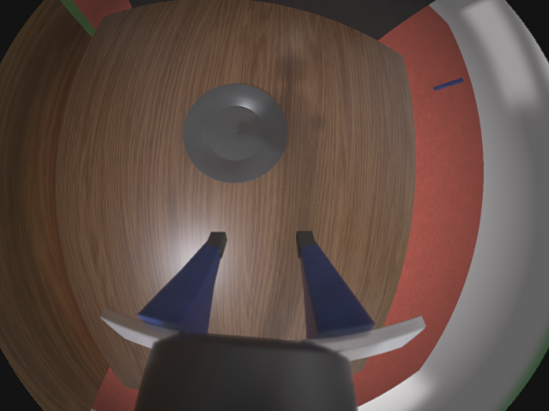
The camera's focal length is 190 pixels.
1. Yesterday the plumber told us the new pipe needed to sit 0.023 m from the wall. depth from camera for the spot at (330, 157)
0.346 m
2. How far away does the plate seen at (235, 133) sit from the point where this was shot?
0.297 m
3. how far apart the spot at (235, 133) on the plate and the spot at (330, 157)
0.18 m
